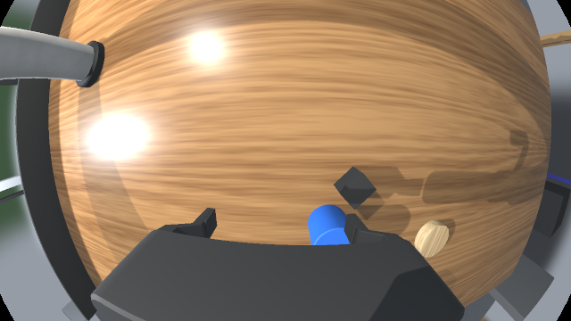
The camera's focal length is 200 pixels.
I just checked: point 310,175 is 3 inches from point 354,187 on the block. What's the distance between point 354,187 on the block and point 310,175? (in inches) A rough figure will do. I get 3 inches.
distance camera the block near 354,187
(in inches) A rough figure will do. 10 inches.
